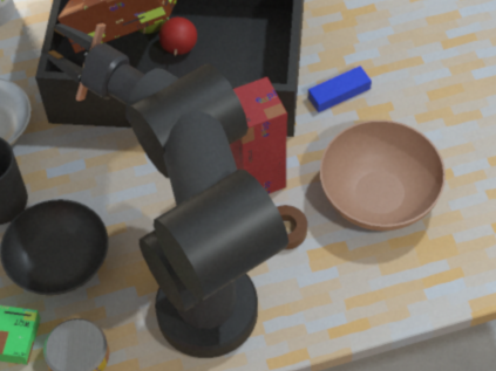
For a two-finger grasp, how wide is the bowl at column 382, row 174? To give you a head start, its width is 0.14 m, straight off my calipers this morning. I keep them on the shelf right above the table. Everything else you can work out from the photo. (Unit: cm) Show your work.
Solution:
Real size ≈ 14.0 cm (from the question)
So the width is 14.0 cm.
